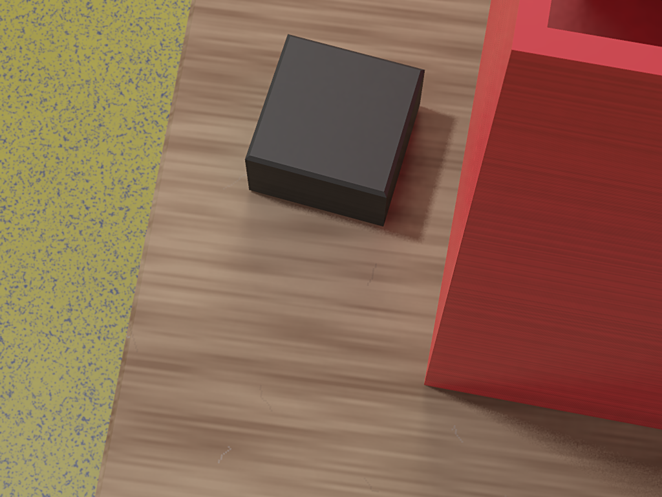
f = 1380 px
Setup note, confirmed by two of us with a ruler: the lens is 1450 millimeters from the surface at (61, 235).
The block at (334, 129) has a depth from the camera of 435 millimeters.
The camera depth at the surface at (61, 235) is 1450 millimeters.
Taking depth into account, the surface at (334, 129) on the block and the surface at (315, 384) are 80 millimeters apart.
